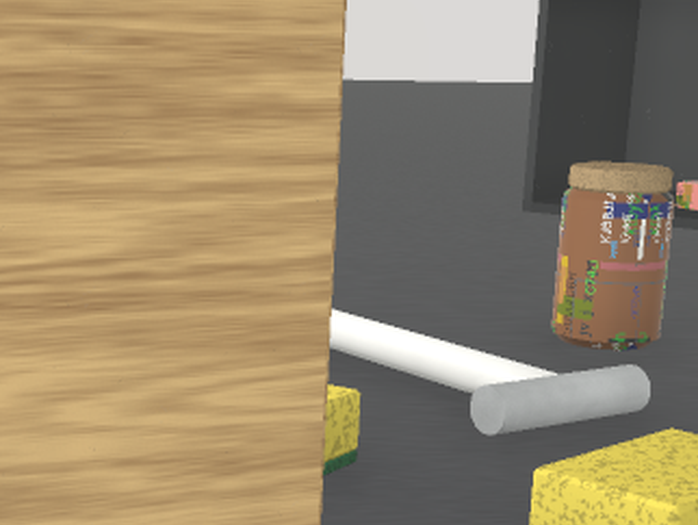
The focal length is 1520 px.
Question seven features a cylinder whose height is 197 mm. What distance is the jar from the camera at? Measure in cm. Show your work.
Actual size ≈ 6.9 cm
Endpoints: (560, 250), (666, 260)
Size in the image = √((666 − 560)² + (260 − 250)²) = 106 px
Depth = focal length × actual size ÷ size in the image = 1520 × 6.9 ÷ 106 = 98.9 cm
